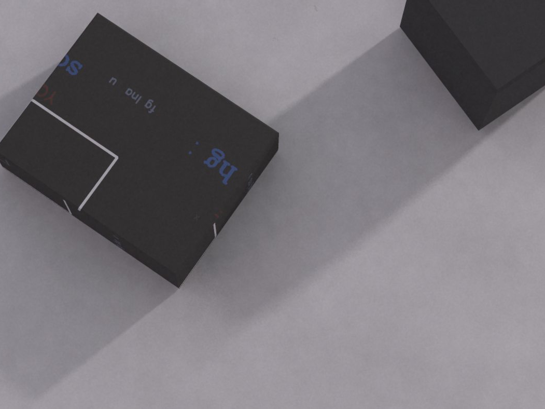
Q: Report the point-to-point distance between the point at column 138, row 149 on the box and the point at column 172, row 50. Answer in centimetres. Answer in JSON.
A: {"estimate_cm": 5.8}
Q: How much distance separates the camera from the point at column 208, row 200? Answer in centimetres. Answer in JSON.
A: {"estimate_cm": 60.5}
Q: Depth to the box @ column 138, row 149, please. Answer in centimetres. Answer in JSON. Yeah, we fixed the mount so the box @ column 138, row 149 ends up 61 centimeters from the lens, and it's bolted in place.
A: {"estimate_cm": 61}
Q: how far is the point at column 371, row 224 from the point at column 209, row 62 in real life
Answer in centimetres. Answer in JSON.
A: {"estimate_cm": 9.5}
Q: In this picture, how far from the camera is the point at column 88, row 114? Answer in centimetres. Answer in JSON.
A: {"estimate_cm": 61.3}
